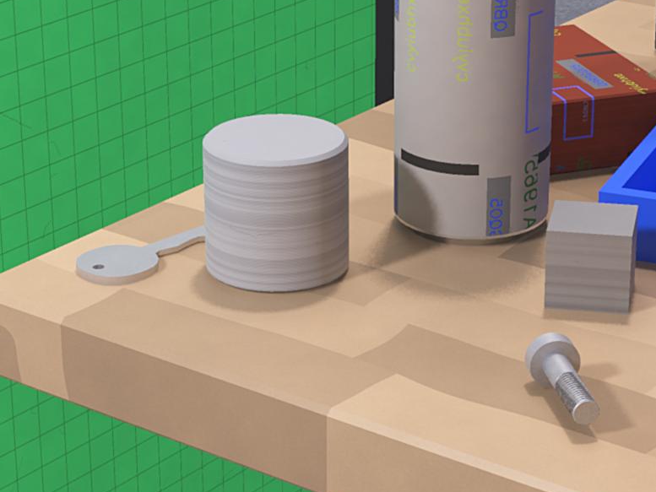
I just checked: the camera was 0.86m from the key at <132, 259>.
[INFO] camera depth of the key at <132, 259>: 0.86m.
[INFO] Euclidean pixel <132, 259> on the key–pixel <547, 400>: 0.19m.
